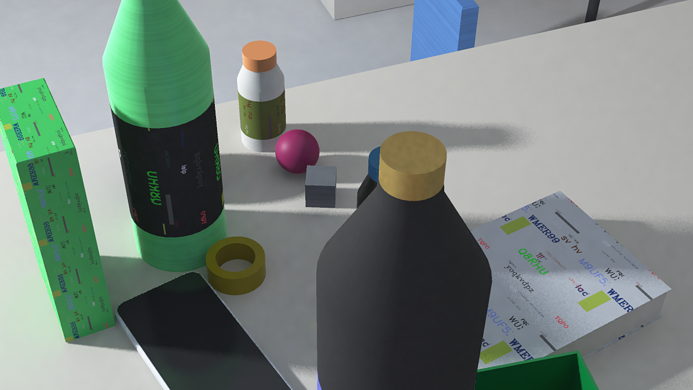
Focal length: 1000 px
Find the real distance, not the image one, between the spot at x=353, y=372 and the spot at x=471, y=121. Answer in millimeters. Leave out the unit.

509

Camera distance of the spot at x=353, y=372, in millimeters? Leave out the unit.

495

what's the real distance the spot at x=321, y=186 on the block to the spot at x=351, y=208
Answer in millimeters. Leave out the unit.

36

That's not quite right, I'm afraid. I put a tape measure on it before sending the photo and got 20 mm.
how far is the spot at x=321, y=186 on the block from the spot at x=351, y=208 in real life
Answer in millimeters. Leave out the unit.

20

